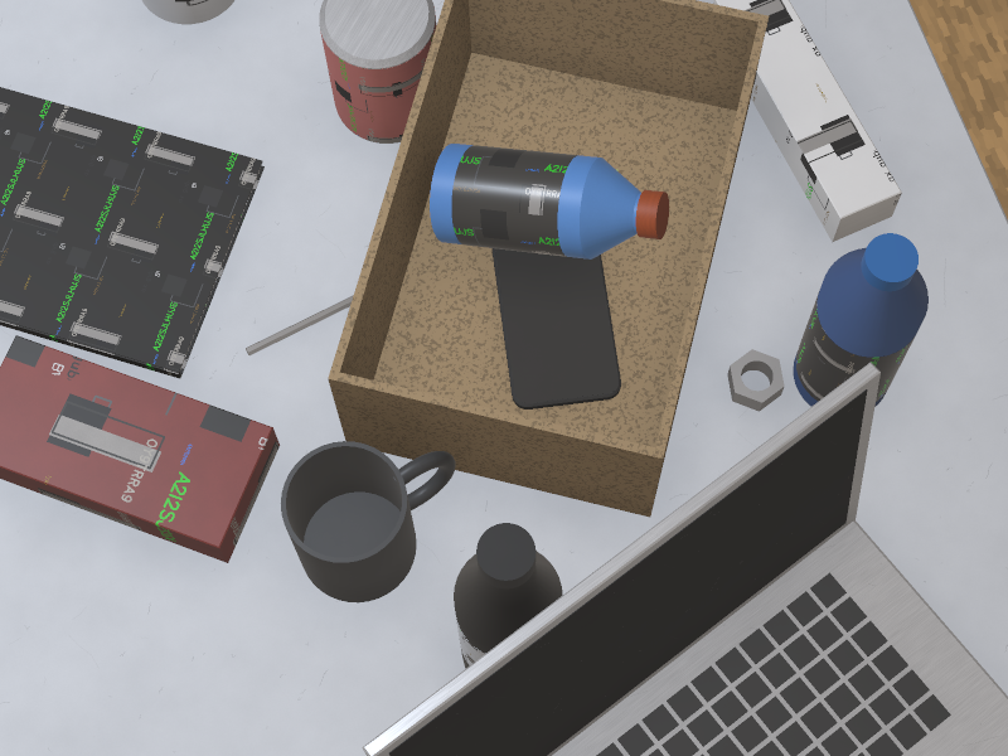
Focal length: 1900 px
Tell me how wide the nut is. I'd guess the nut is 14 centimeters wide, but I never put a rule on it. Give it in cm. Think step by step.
Distance ≈ 121.4 cm
Edges: (728, 370), (782, 390)
Size in the image = √((782 − 728)² + (390 − 370)²) = 58 px
Physical size = distance × size in the image / focal length = 121.4 × 58 / 1900 = 3.7 cm
